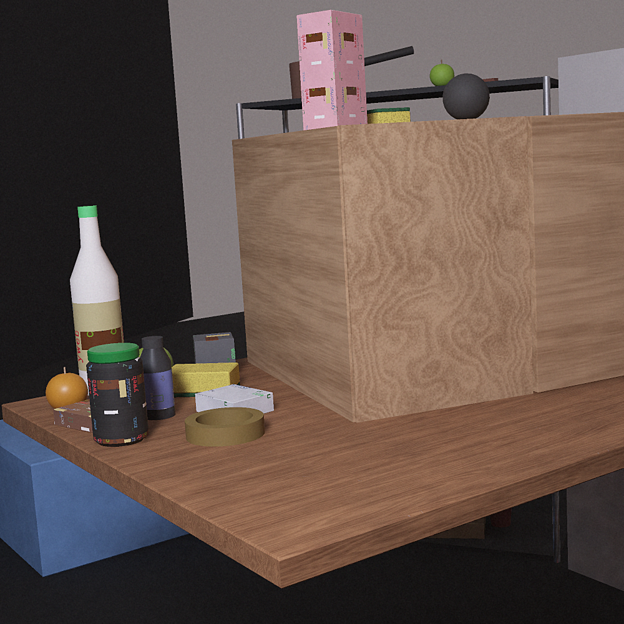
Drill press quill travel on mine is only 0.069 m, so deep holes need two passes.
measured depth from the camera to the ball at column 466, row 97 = 1.37 m
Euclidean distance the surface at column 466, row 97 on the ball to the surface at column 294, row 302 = 0.4 m
